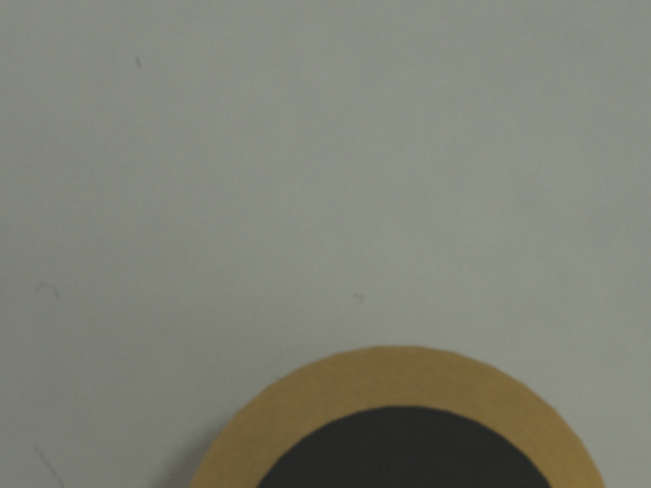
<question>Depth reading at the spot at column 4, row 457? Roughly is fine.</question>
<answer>14 in.</answer>
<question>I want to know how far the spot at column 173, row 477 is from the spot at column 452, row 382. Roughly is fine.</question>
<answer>4 in.</answer>
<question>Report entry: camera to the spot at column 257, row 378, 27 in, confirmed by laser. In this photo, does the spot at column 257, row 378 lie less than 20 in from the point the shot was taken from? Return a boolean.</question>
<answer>False</answer>
